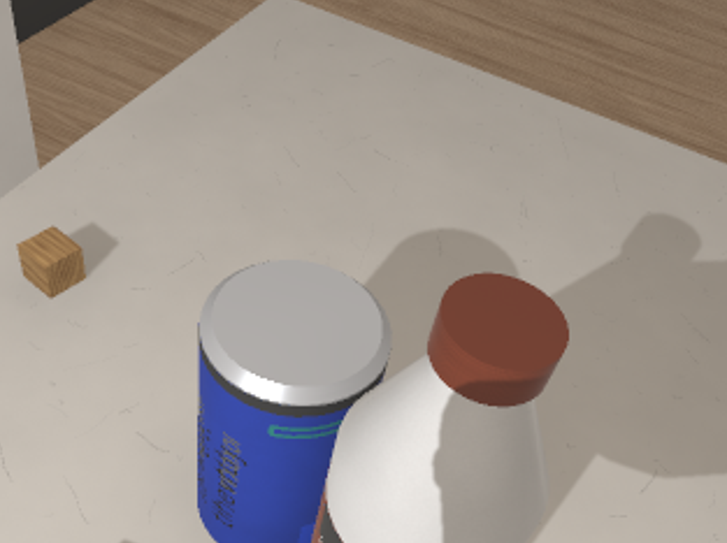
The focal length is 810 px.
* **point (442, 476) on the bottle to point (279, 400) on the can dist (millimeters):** 74
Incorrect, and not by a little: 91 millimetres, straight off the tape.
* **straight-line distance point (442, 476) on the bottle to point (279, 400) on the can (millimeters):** 91
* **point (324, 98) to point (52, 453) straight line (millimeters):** 415
